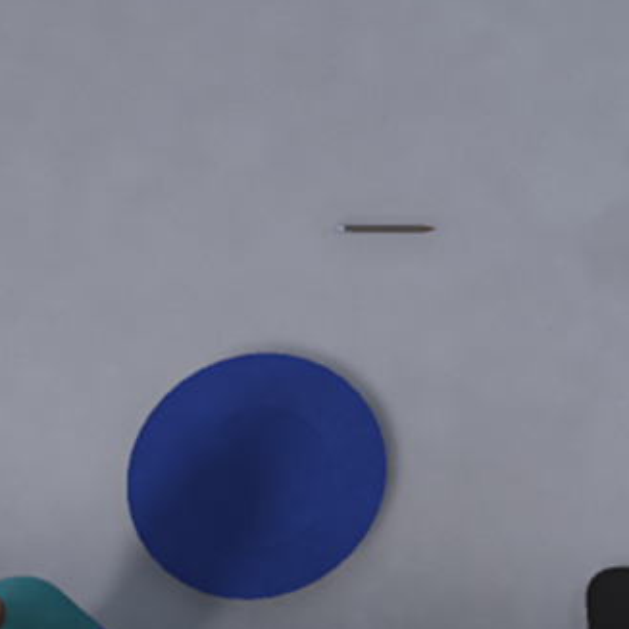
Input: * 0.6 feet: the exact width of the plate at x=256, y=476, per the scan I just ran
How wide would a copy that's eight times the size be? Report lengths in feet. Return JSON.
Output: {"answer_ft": 4.8}
